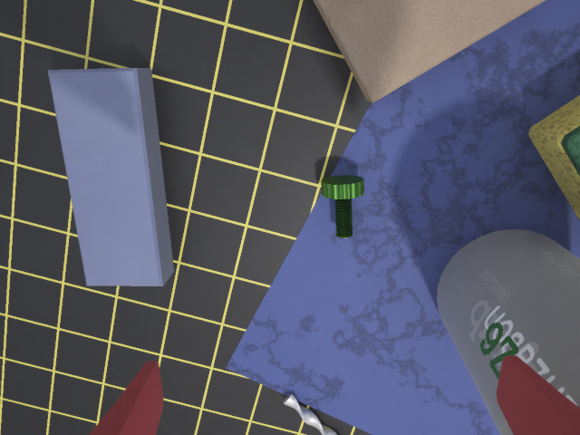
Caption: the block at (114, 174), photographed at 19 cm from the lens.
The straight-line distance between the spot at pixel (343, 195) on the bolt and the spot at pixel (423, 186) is 4.2 cm.
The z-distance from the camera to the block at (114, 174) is 19 cm.
